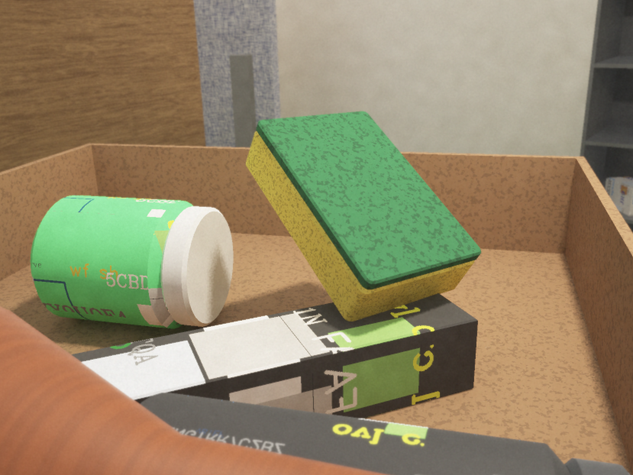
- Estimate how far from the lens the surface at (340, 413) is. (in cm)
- 27.5 centimeters
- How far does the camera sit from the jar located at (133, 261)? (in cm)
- 33.1 centimeters
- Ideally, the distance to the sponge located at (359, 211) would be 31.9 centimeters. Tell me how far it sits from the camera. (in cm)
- 29.7 centimeters
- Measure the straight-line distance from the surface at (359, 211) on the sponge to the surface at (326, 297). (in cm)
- 11.9 centimeters
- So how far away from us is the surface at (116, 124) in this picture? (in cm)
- 416.4 centimeters
